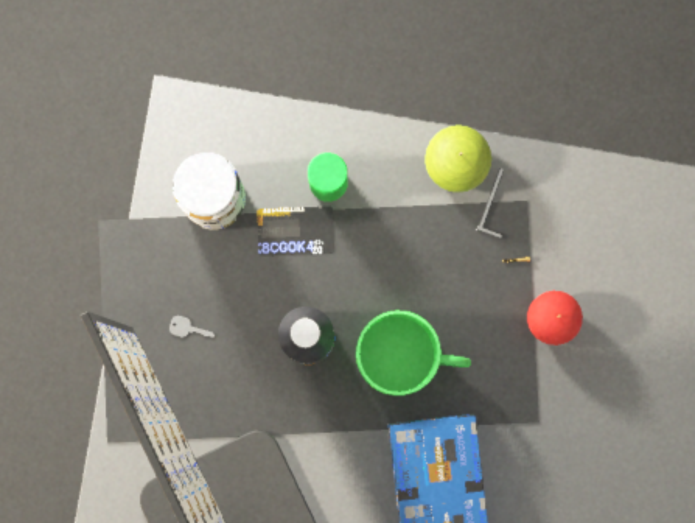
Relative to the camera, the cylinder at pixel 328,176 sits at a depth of 1.9 metres.
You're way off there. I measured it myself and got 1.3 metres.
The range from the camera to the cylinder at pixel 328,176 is 1.3 metres.
